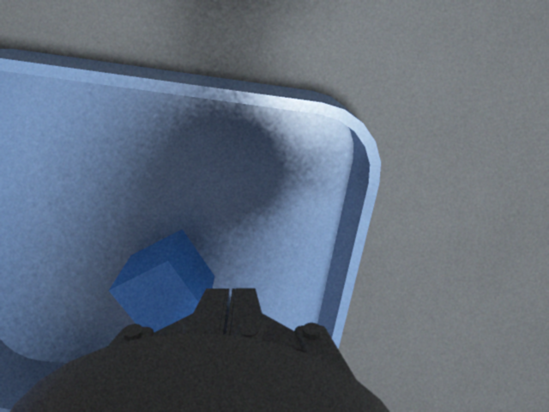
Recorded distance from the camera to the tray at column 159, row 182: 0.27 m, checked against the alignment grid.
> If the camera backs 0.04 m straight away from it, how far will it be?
0.31 m
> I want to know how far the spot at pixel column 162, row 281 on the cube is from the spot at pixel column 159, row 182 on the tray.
approximately 0.066 m
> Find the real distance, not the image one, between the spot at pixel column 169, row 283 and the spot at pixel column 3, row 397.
approximately 0.162 m
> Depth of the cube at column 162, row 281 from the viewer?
approximately 0.248 m
